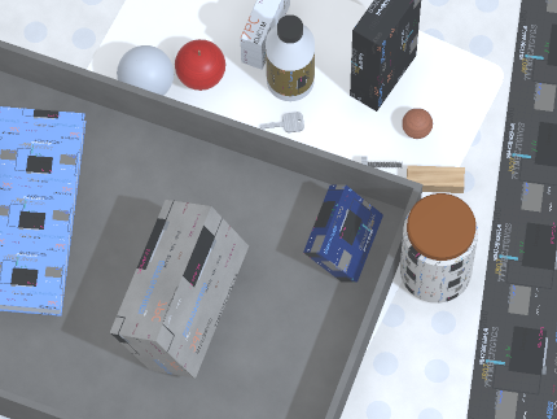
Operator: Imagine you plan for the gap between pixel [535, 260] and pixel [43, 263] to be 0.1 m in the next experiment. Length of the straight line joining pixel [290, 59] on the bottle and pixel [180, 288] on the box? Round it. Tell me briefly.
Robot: Straight line: 0.3 m.
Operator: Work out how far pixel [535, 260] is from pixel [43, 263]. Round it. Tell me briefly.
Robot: Approximately 1.2 m.
